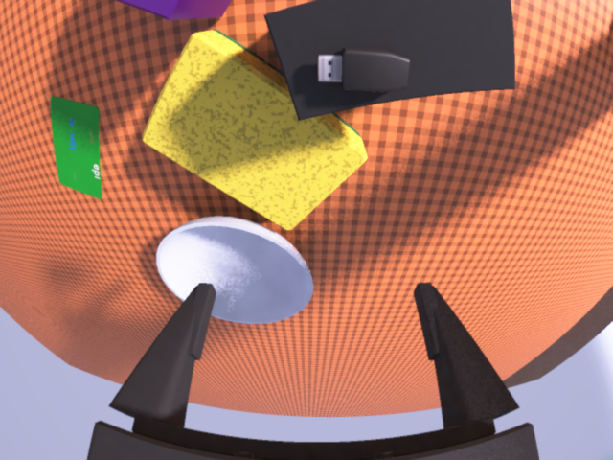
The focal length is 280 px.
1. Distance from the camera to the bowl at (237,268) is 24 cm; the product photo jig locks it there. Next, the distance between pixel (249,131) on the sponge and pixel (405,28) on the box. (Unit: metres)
It comes to 0.087 m.
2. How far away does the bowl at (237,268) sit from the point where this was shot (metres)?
That's 0.24 m.
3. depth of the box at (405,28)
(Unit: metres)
The depth is 0.064 m.
